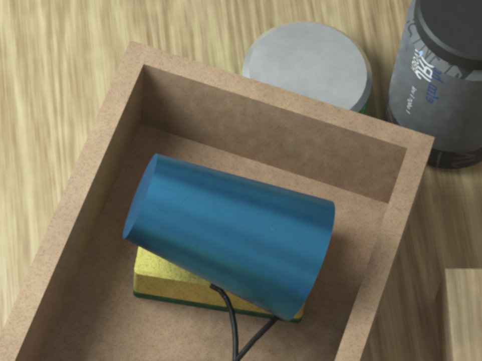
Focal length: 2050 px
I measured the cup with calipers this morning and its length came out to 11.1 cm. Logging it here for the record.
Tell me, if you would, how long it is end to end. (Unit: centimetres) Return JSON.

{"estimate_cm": 11.1}

